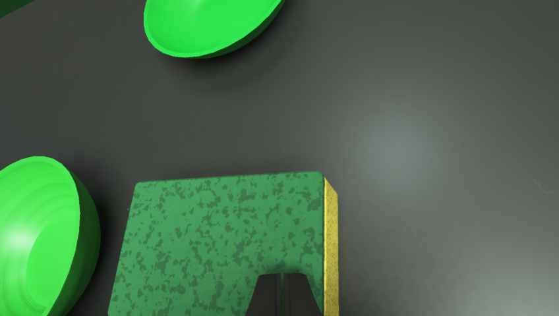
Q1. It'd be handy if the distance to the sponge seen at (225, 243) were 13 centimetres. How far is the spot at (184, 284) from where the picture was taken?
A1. Approximately 13.6 centimetres

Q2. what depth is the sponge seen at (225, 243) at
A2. Approximately 13.6 centimetres

